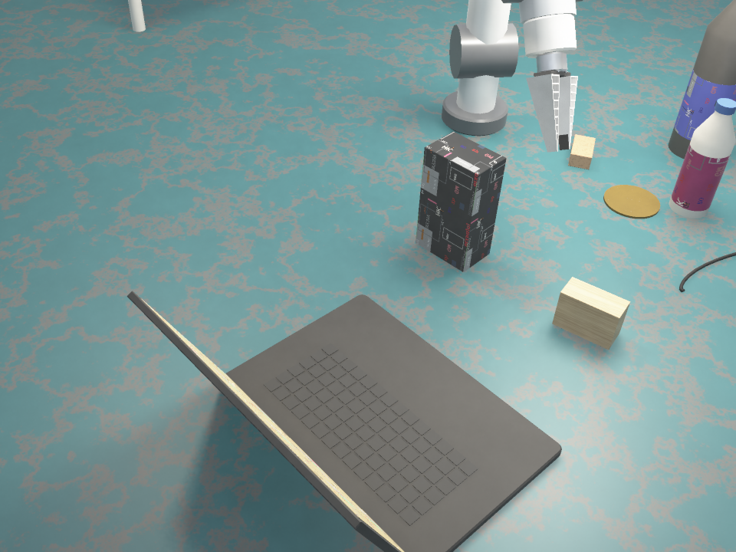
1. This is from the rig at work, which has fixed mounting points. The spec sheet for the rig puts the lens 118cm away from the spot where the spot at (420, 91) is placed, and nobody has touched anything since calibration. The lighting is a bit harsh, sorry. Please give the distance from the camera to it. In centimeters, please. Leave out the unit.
118
